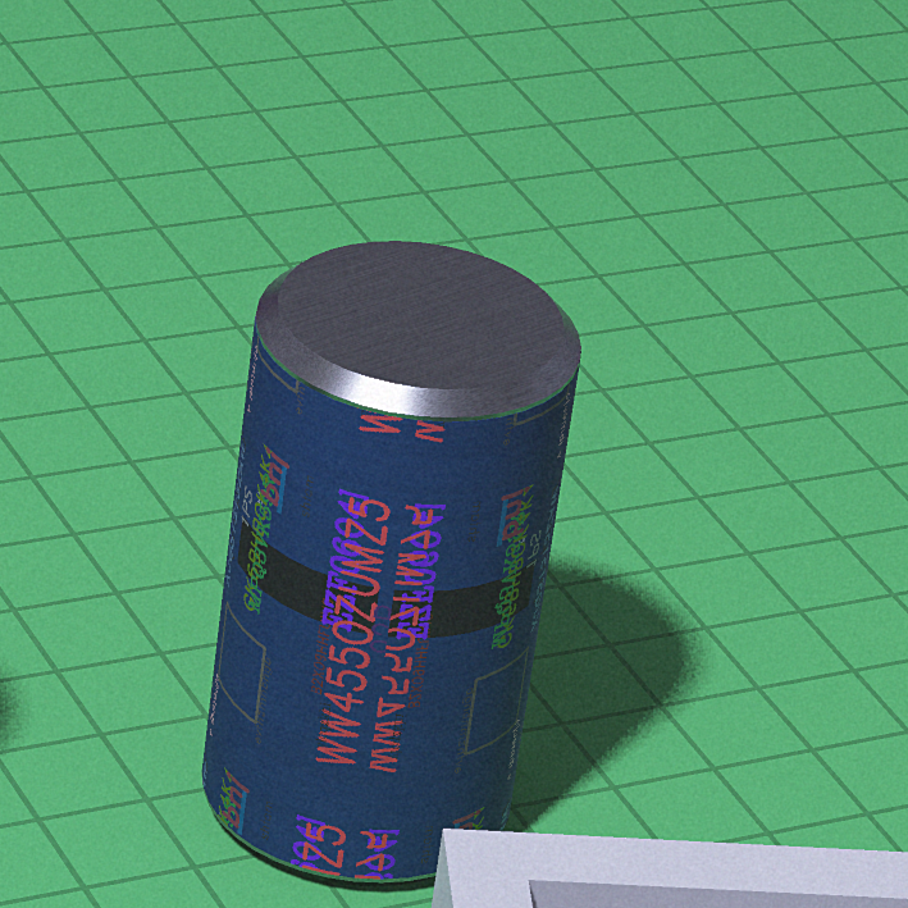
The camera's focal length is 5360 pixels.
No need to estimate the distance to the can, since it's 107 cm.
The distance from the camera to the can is 107 cm.
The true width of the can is 6.5 cm.
